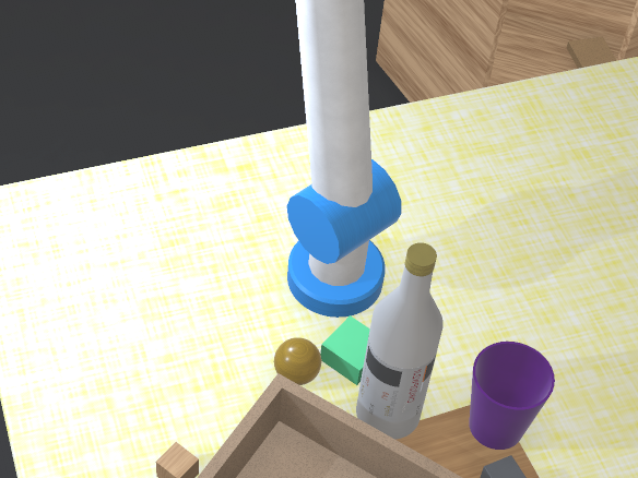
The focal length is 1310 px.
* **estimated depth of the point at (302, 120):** 2.9 metres
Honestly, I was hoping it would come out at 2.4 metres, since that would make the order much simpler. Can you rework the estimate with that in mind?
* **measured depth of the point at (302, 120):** 2.9 metres
